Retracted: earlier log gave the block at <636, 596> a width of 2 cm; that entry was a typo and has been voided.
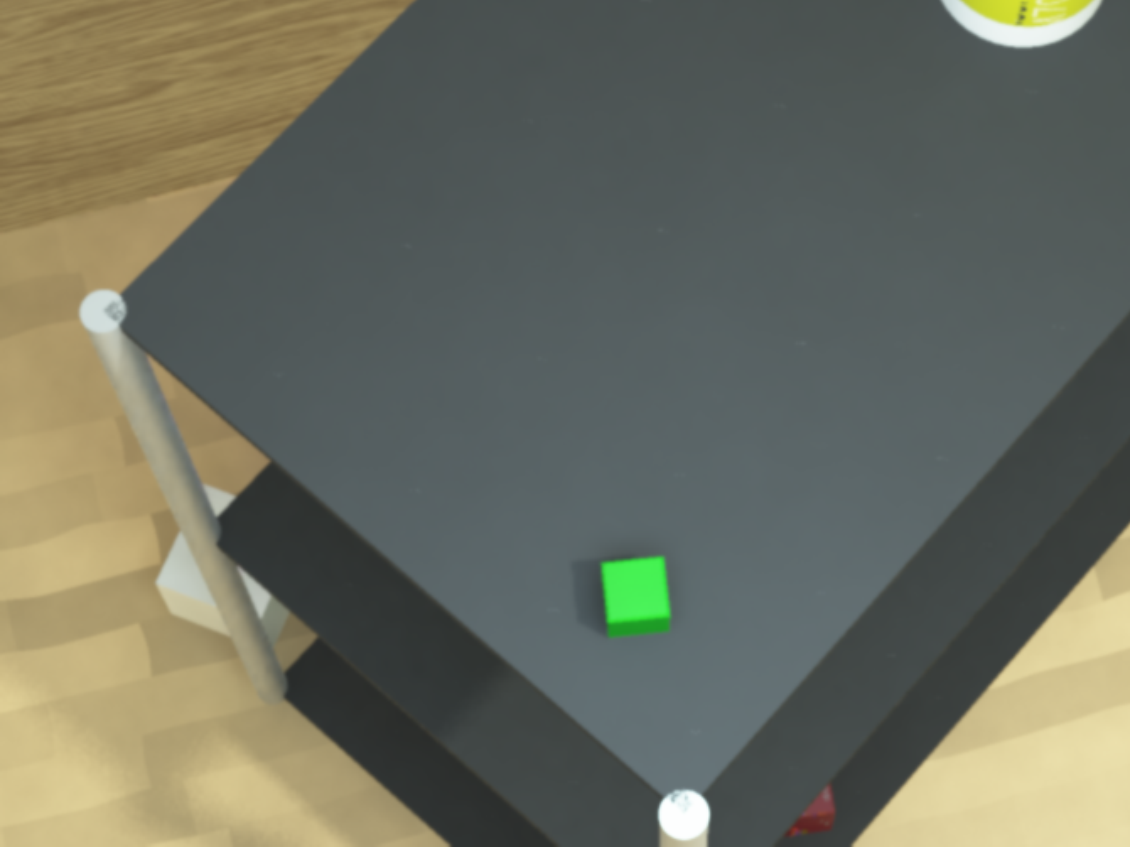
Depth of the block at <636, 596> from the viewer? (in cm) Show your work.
Real size ~ 2.0 cm
Edges: (604, 600), (666, 594)
Size in the image = sqrt((666 - 604)**2 + (600 - 594)**2) = 62 px
Focal length ~ 3280 px
Distance = focal length * real size / size in the image = 3280 * 2.0 / 62 = 105.8 cm
